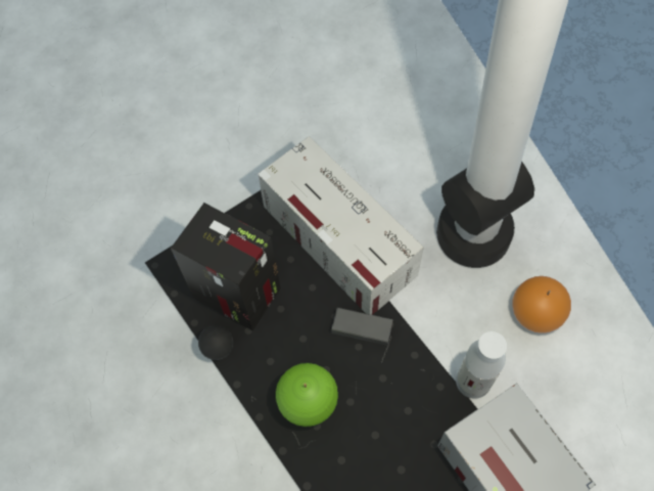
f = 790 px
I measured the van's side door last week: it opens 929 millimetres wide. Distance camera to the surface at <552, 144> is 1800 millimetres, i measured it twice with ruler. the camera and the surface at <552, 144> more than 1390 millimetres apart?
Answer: yep
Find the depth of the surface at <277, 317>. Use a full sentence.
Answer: Measured from the camera, the surface at <277, 317> is 873 millimetres away.
